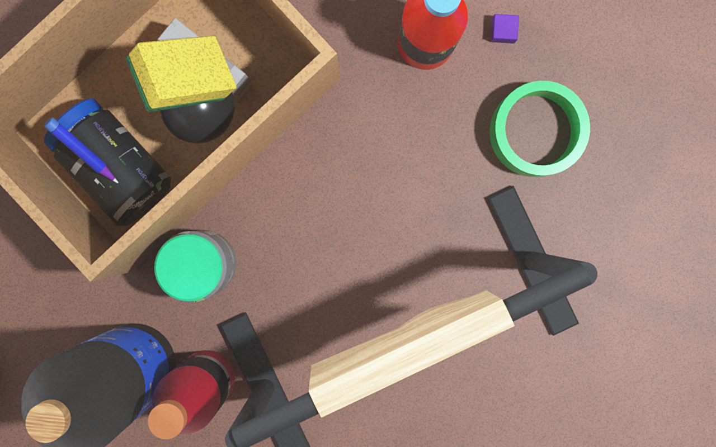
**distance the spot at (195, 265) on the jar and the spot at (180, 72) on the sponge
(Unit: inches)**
7.4 inches

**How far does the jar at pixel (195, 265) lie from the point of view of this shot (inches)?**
39.1 inches

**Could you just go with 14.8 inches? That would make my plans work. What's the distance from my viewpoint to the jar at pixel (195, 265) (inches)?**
39.1 inches

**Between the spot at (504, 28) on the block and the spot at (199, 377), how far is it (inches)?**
18.4 inches

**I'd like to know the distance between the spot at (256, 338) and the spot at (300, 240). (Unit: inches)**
4.4 inches

